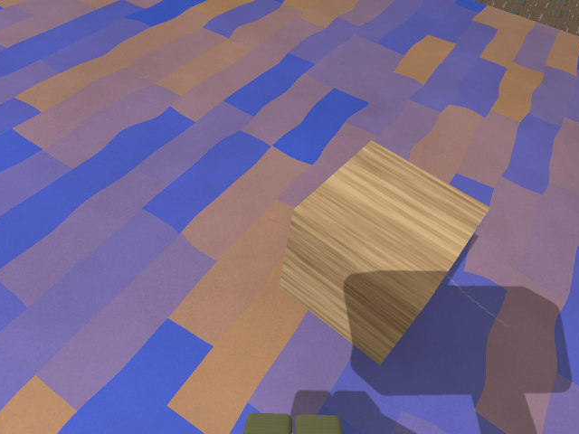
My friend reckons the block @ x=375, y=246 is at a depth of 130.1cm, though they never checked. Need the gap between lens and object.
~11.6cm.

